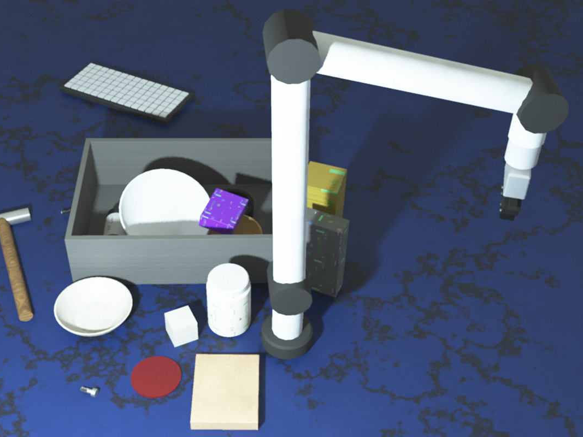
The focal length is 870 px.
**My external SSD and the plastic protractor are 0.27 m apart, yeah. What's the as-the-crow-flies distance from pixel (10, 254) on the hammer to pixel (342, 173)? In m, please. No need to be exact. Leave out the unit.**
0.7

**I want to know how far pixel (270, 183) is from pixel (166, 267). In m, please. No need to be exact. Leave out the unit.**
0.4

